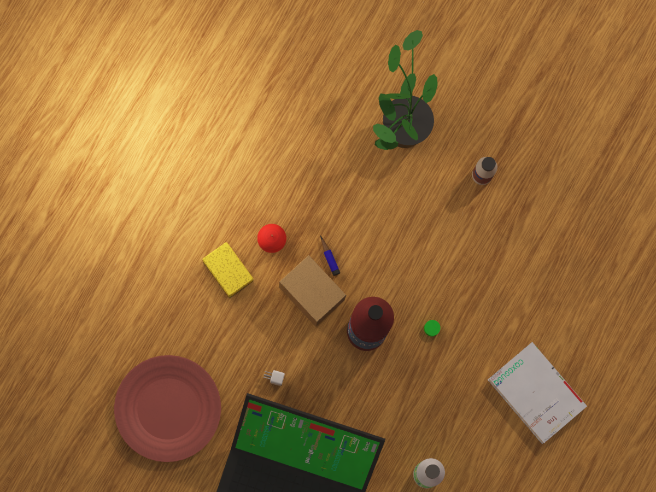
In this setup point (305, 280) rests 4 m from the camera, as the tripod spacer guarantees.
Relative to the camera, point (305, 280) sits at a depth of 4 m.
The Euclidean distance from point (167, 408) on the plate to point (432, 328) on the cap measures 0.61 m.
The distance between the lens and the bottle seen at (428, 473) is 3.88 m.
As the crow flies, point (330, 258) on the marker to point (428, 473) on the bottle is 0.54 m.
